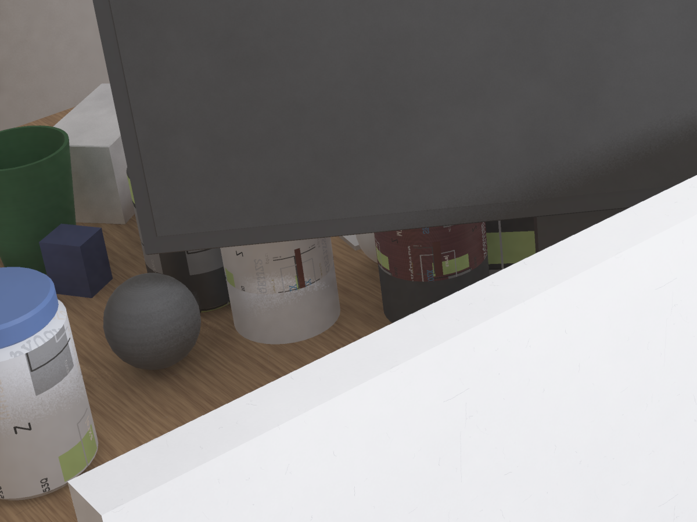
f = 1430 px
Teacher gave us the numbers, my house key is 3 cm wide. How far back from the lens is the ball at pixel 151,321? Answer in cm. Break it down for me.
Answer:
Actual size ≈ 6.4 cm
Opposite edges: (103, 321), (200, 321)
Apparent size = 200 - 103 = 97 px
Depth = focal length × actual size / apparent size = 1430 × 6.4 / 97 = 94.4 cm
